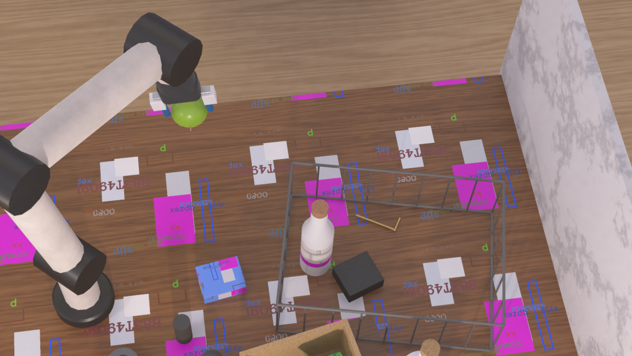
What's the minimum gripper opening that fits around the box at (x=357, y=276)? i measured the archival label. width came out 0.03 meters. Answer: 0.08 meters
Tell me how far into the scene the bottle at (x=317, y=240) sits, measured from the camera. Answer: 2 meters
